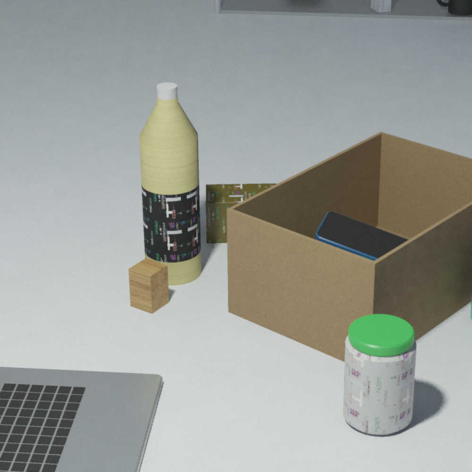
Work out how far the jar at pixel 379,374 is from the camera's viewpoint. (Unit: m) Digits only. 1.61
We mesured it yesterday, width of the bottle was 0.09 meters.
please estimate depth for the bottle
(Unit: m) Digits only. 2.03
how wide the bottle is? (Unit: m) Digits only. 0.09
